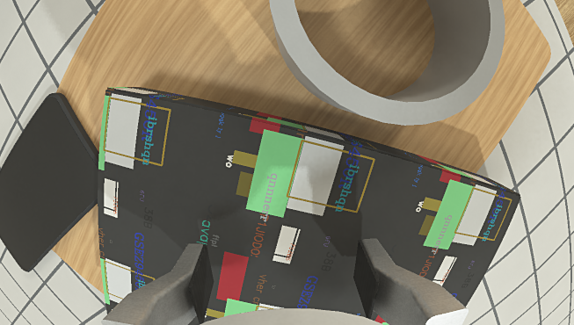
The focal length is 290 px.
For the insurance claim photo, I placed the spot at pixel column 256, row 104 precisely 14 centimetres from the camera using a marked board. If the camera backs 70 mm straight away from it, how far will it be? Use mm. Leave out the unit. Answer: 210
